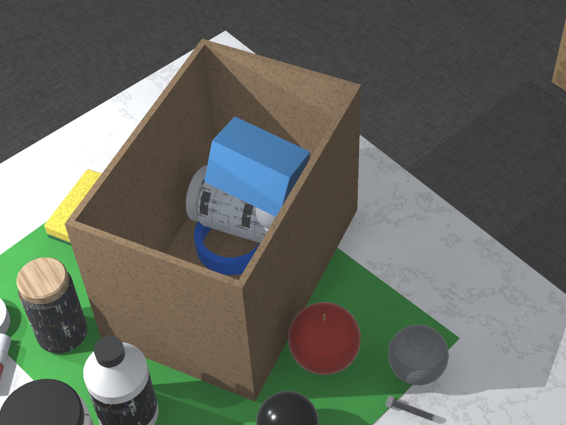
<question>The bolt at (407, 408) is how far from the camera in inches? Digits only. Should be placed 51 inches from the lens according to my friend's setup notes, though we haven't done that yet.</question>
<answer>45.1</answer>
